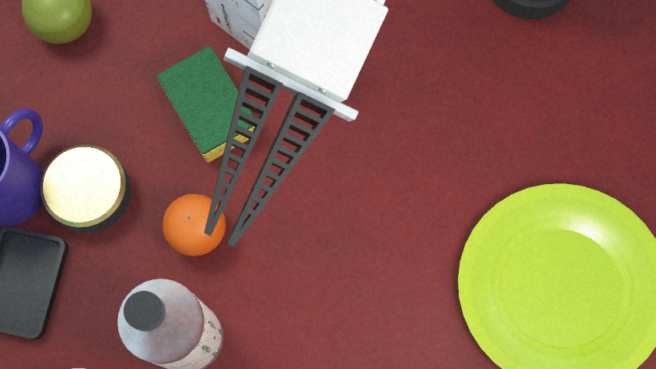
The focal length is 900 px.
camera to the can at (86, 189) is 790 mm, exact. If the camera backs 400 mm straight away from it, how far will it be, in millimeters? 1190 mm
